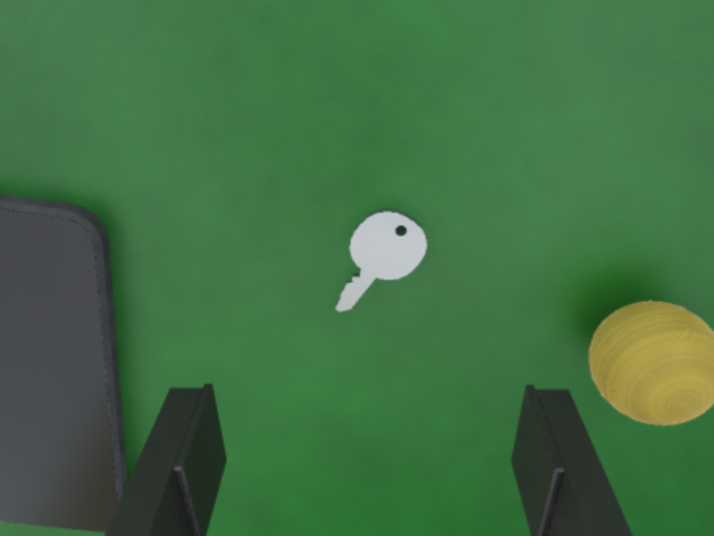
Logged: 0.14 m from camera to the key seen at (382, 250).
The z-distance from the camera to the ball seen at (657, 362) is 0.126 m.
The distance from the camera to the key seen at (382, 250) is 0.14 m.
